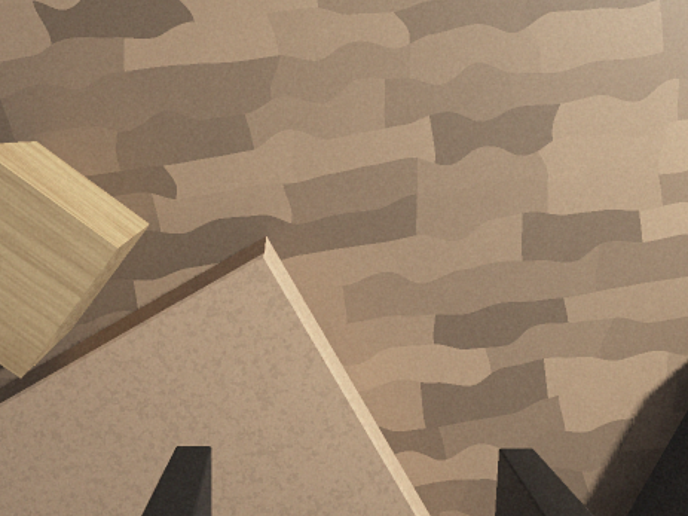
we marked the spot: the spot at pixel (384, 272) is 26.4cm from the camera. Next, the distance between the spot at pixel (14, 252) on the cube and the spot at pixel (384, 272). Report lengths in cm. 13.3cm.
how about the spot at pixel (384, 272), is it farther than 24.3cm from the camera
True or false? True.
